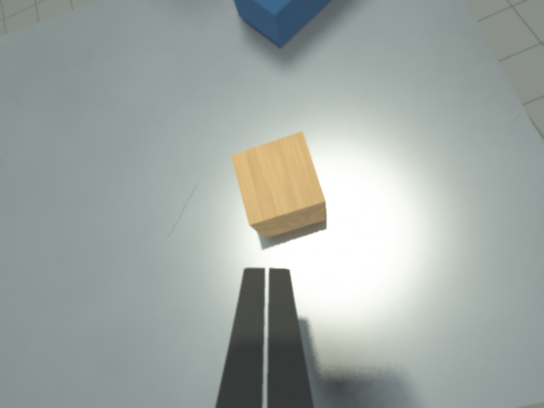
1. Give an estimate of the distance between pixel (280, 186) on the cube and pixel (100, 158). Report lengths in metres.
0.142
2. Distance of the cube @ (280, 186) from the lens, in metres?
0.164
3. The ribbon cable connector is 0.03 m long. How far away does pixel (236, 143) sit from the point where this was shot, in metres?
0.217
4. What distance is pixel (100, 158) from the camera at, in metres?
0.233
